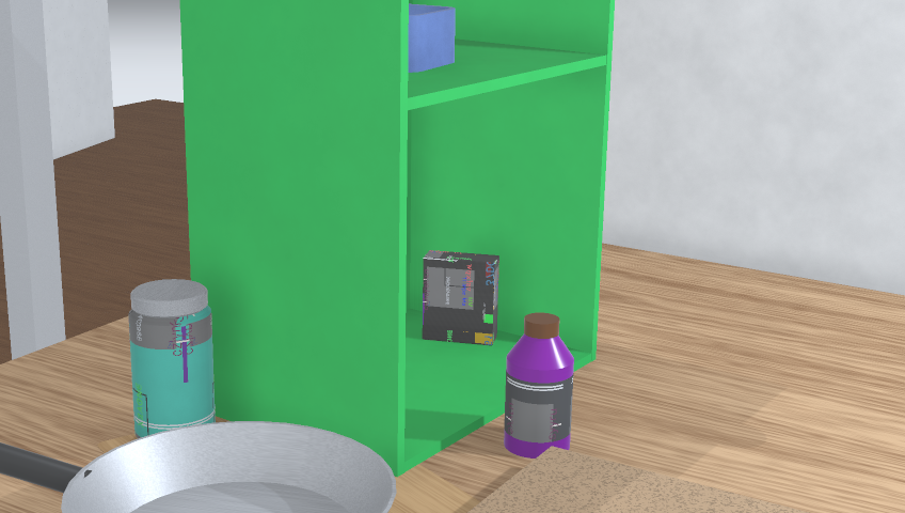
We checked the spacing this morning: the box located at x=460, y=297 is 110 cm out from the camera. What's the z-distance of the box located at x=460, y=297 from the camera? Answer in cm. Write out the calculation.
Depth ≈ 110.0 cm (from the question)
There's nothing to calculate: the depth is 110.0 cm.
